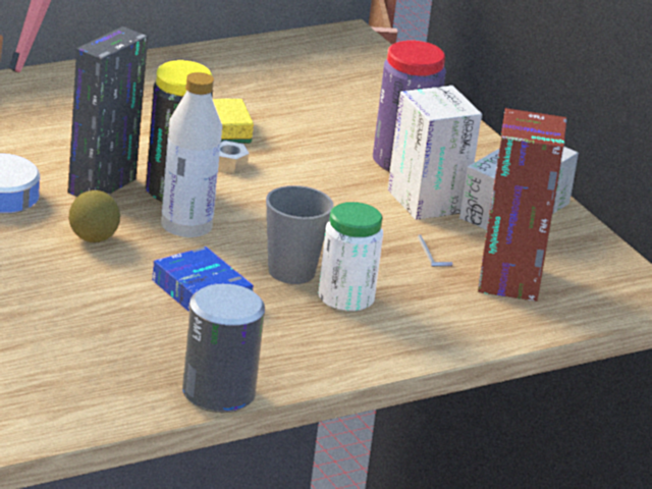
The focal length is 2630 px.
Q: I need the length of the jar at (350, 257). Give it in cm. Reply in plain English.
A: That's around 12 centimeters.
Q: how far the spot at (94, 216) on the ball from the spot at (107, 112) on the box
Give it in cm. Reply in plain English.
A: Around 13 centimeters.
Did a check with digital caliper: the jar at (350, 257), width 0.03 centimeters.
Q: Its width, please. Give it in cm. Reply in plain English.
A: It looks closer to 6 centimeters, so I'd double-check that 0.03 centimeters.
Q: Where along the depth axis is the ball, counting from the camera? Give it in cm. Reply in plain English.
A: 285 centimeters.
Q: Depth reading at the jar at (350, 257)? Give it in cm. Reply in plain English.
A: It's 277 centimeters away.
